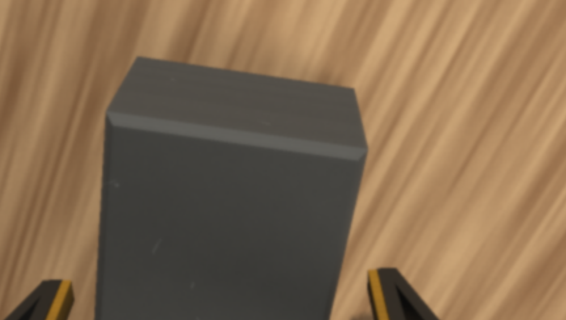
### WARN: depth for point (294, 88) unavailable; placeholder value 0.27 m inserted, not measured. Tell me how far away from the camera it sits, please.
0.114 m

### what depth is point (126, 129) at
0.096 m

